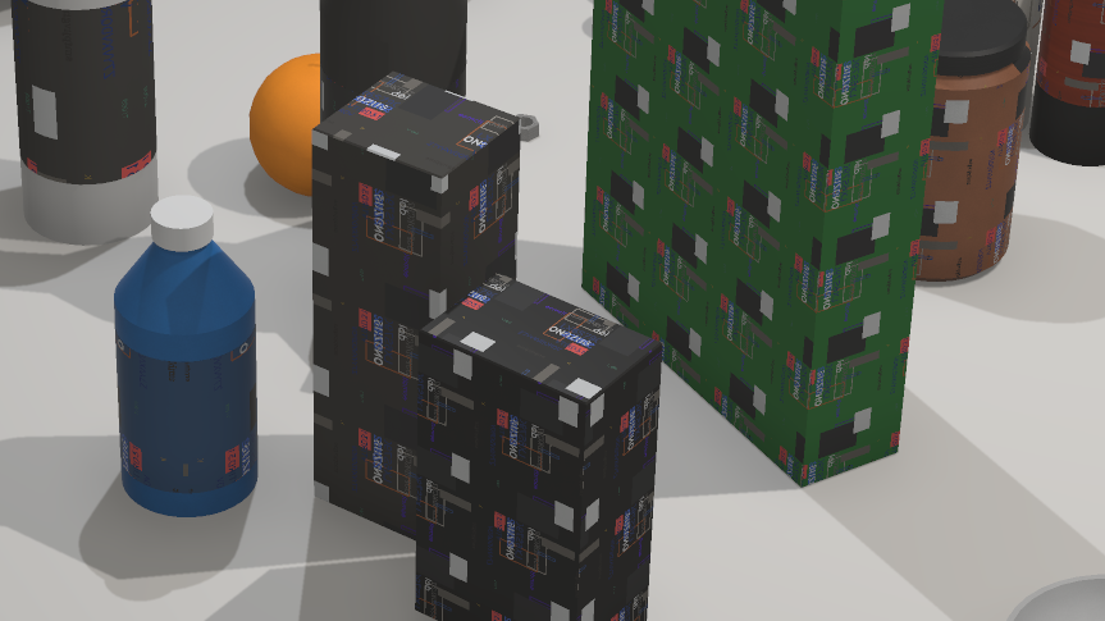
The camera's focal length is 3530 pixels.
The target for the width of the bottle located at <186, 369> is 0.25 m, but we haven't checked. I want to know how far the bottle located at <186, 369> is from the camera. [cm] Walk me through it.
True span: about 6.7 cm
Opposite edges: (117, 358), (255, 353)
Span in the image = sqrt((255 - 117)^2 + (358 - 353)^2) = 138 px
Distance = focal length * true span / span in the image = 3530 * 6.7 / 138 = 171.4 cm
